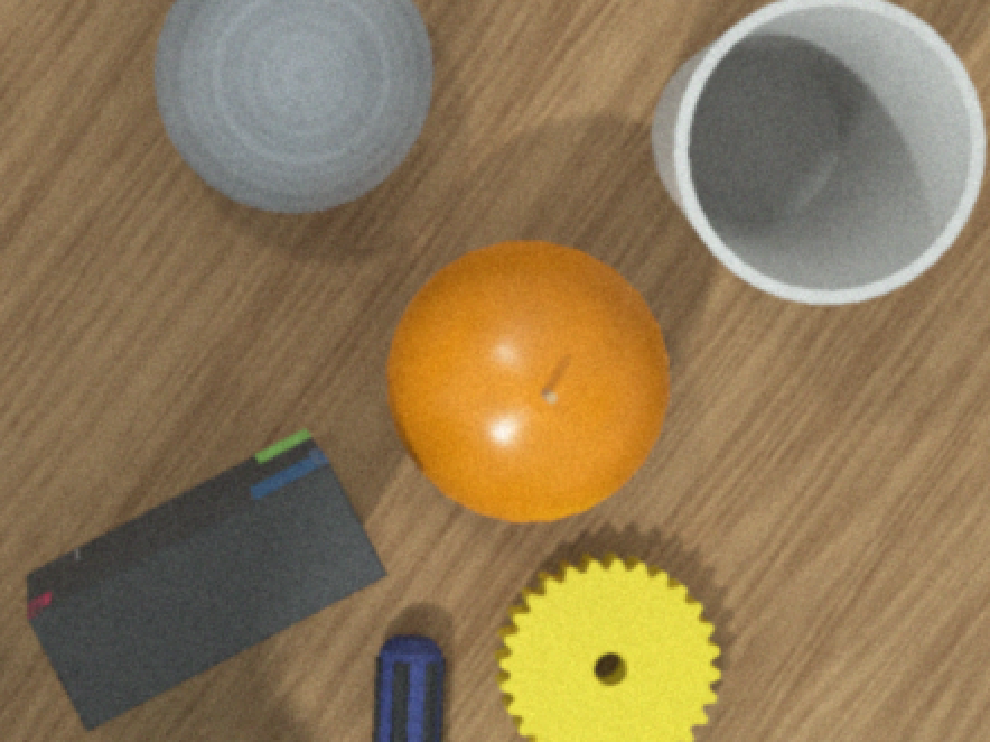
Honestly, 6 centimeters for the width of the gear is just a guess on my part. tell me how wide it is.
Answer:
5.3 centimeters
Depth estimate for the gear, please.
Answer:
Approximately 93.7 centimeters.
